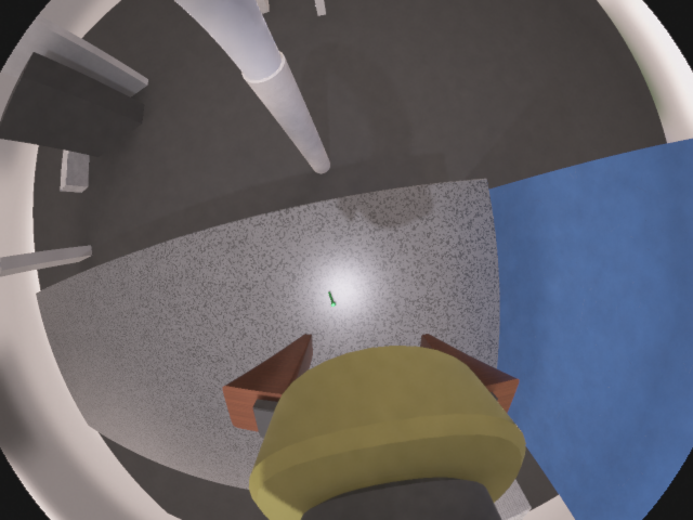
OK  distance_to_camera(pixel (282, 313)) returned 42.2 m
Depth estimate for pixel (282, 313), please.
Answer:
Roughly 42.2 cm. The 42.2 m figure must have the wrong number or unit.
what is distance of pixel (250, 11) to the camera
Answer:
approximately 17.7 cm
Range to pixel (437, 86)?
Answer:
approximately 106.8 cm
